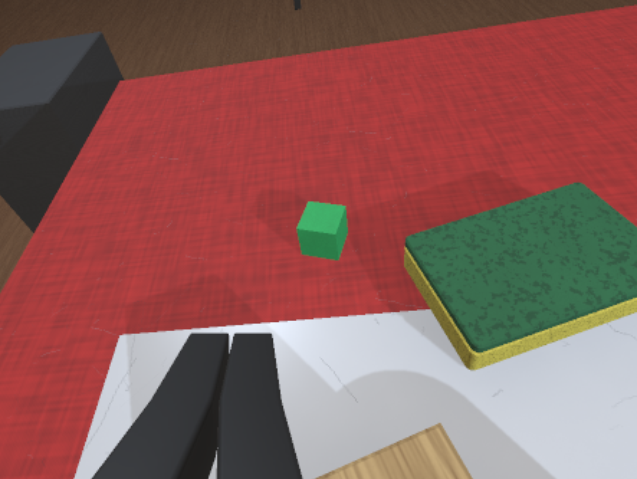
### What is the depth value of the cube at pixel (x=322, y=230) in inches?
9.5 inches.

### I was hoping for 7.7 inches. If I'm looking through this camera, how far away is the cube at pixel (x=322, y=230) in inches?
Looks like 9.5 inches.

